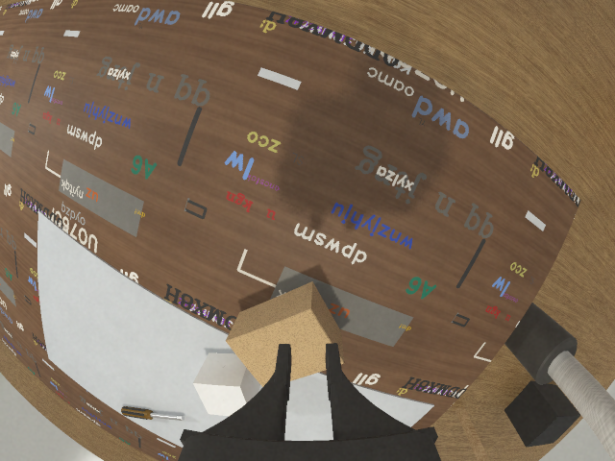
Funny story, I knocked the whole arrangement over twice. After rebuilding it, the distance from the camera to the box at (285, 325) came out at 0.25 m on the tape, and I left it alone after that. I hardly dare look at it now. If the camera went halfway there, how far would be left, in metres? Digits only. 0.125
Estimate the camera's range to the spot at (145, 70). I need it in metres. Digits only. 0.25
